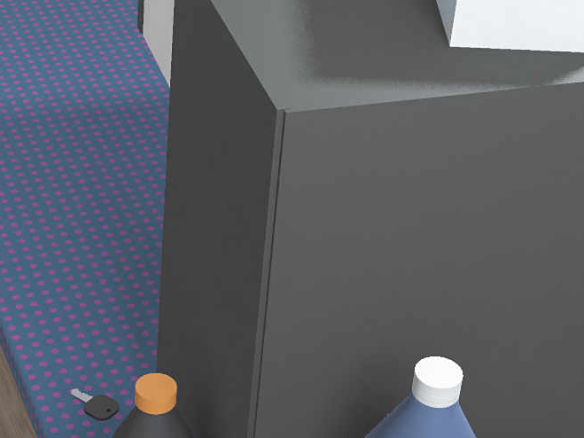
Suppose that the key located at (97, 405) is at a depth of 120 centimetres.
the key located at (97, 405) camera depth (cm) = 120
